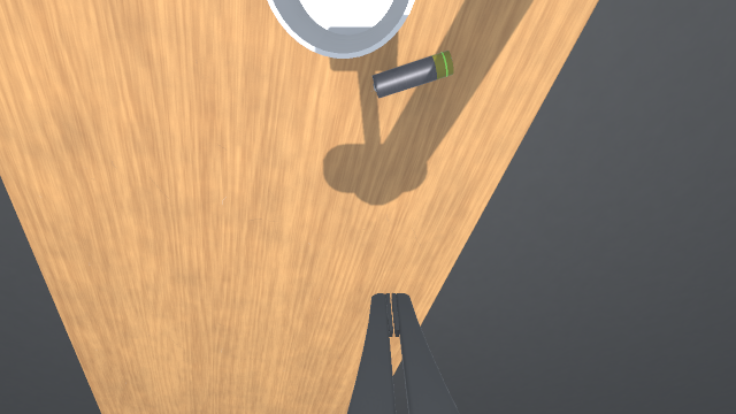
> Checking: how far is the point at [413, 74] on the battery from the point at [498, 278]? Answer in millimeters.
Around 1462 millimetres
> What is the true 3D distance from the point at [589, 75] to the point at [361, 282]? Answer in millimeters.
Around 1055 millimetres
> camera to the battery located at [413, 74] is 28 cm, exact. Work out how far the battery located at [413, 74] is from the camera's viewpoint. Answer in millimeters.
280 millimetres
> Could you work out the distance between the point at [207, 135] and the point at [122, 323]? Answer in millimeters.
Around 363 millimetres
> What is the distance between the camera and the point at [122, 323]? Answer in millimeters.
Around 490 millimetres
